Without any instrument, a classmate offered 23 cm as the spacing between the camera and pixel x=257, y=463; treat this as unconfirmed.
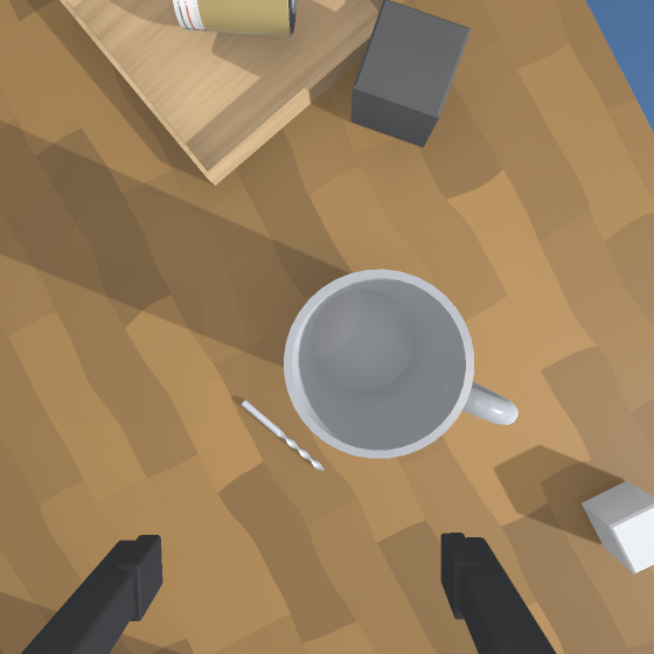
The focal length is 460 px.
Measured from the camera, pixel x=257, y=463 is 28 cm away.
